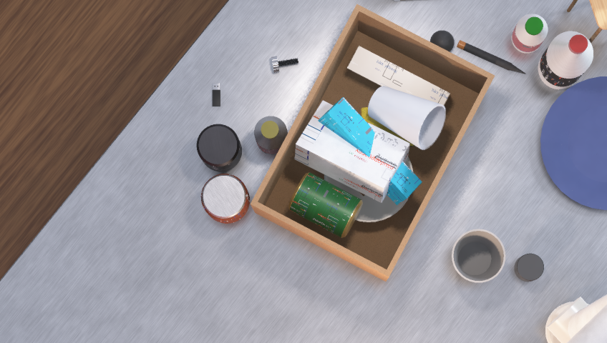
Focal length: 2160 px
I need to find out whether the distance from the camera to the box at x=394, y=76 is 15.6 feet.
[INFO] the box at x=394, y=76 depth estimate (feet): 12.2
